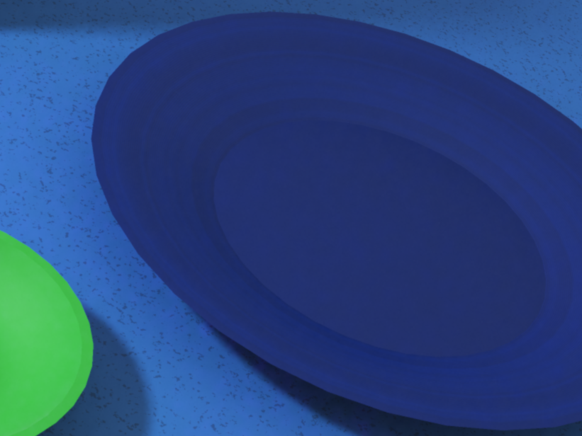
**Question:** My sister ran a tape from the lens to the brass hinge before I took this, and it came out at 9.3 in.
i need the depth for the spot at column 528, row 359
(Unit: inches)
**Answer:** Relative to the camera, the spot at column 528, row 359 sits at a depth of 20.8 in.

